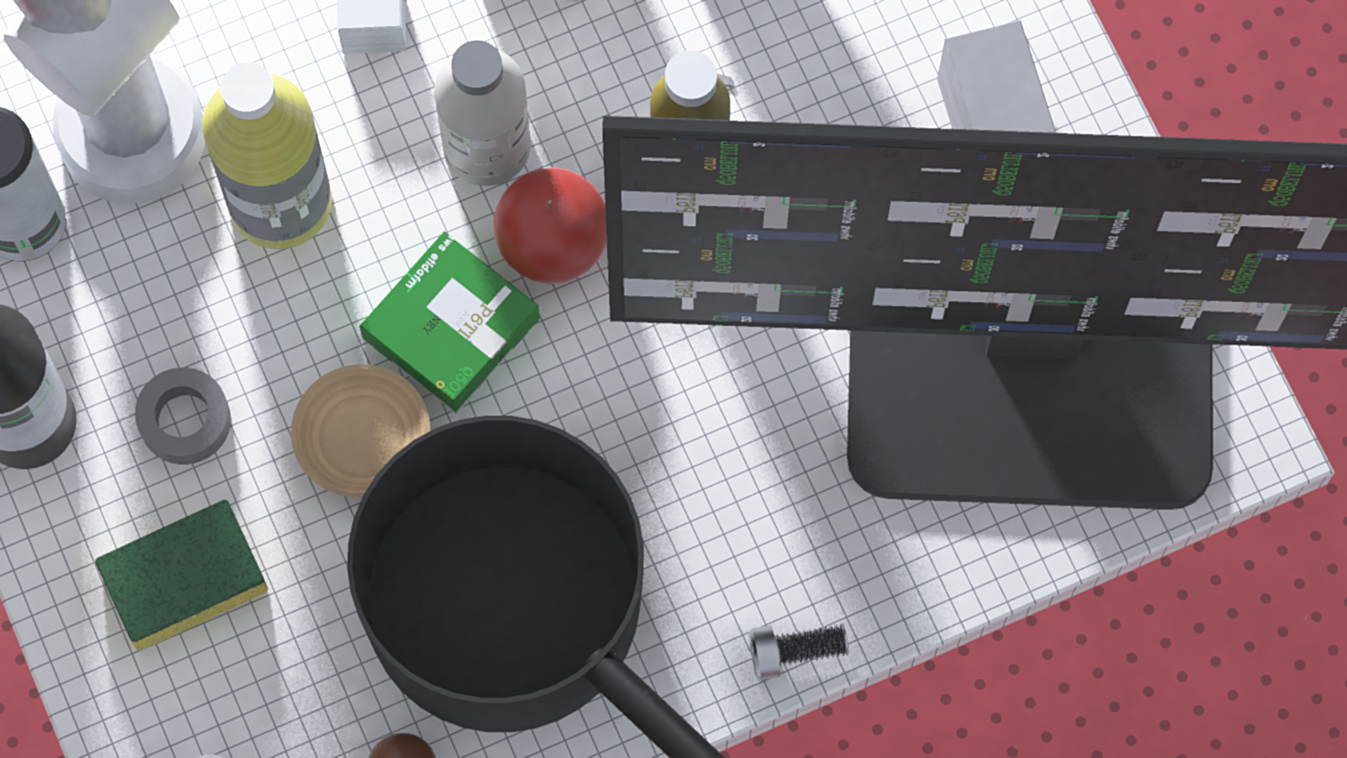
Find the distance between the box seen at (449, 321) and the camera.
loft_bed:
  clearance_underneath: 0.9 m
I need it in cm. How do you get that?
Physical size ≈ 7.9 cm
Opposite edges: (401, 279), (499, 364)
Size in the image = √((499 − 401)² + (364 − 279)²) = 130 px
Focal length ≈ 3670 px
Depth = focal length × physical size / size in the image = 3670 × 7.9 / 130 = 223.0 cm
